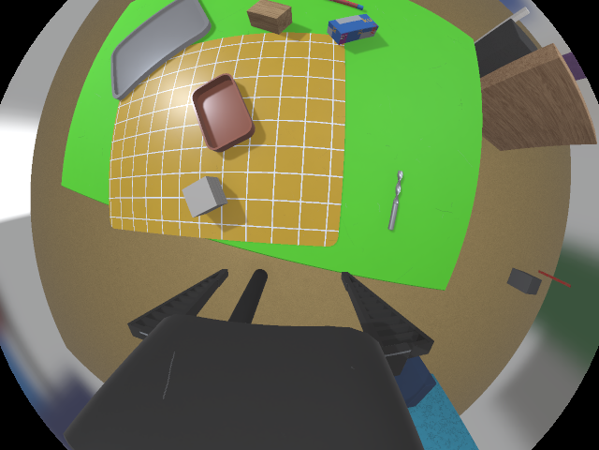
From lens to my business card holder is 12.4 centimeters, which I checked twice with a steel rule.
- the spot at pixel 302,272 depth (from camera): 117.9 centimeters
